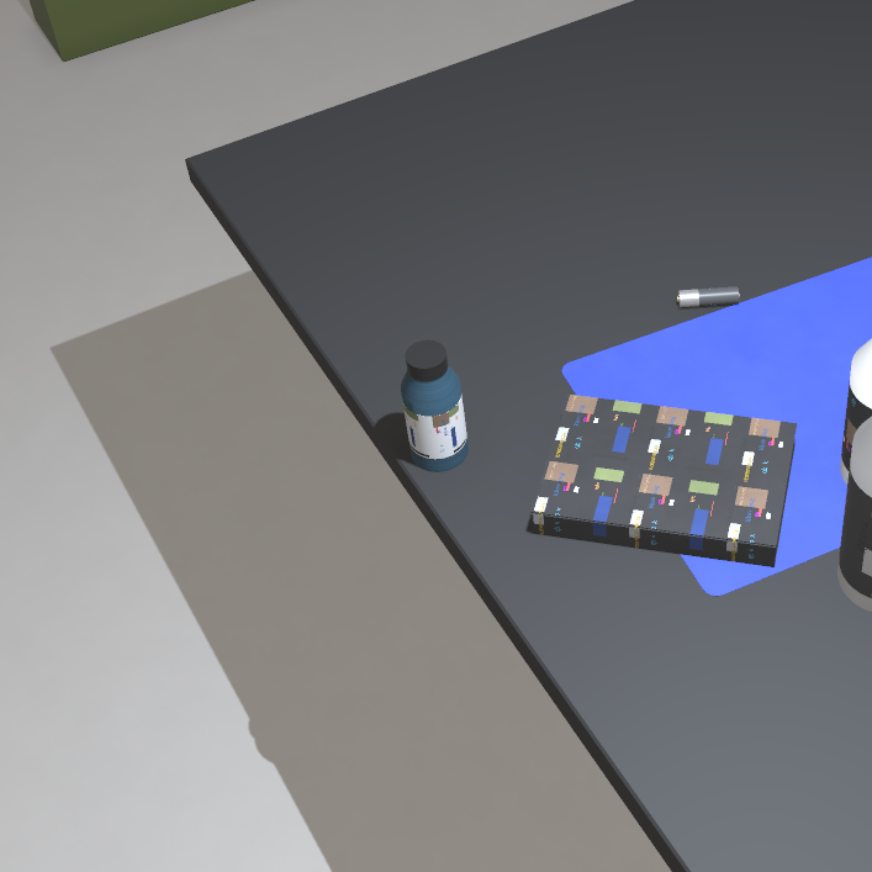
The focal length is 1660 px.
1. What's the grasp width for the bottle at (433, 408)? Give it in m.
approximately 0.04 m
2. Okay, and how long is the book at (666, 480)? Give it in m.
approximately 0.18 m
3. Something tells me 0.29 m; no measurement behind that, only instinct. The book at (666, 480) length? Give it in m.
approximately 0.18 m
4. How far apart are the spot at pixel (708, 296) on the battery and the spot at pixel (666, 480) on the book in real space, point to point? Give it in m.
approximately 0.22 m
